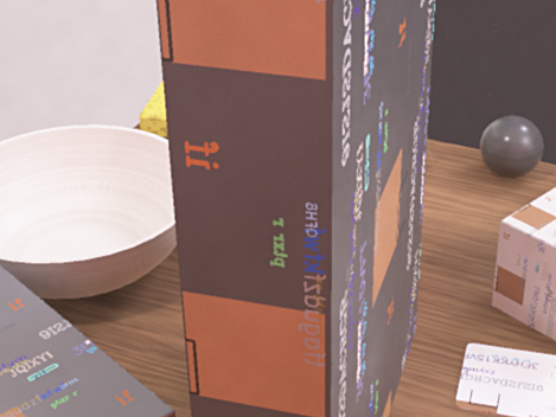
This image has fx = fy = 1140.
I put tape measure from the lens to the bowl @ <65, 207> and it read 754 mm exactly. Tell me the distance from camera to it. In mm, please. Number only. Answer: 754
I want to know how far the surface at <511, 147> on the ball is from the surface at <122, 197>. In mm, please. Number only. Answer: 262
